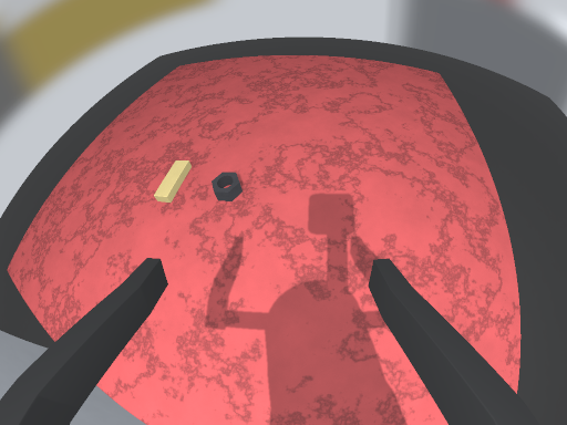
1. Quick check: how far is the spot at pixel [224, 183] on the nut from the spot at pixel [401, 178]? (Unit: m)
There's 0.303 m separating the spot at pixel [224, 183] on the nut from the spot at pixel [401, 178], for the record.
From what you told me, 0.303 m.
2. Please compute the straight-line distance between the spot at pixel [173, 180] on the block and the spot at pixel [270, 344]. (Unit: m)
It comes to 0.321 m.
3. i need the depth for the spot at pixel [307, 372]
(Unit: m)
That's 0.229 m.
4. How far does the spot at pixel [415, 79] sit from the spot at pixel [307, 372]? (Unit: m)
It comes to 0.828 m.
